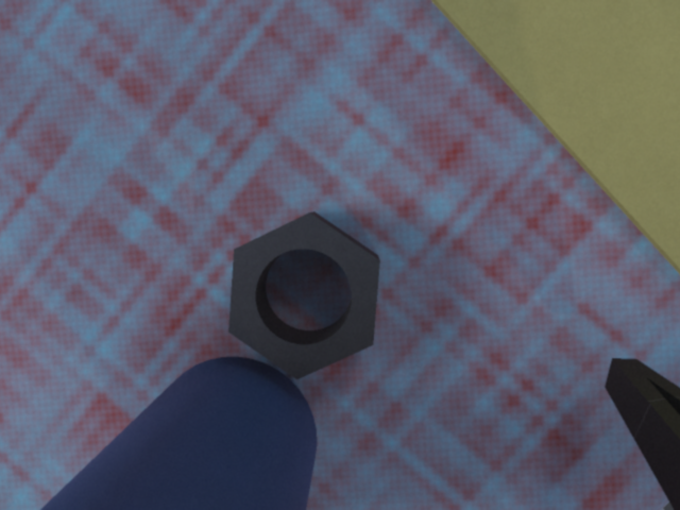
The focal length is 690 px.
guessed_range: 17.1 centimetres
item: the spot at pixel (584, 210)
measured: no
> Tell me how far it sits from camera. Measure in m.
about 0.132 m
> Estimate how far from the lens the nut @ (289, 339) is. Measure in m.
about 0.124 m
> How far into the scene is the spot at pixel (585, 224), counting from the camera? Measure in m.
about 0.132 m
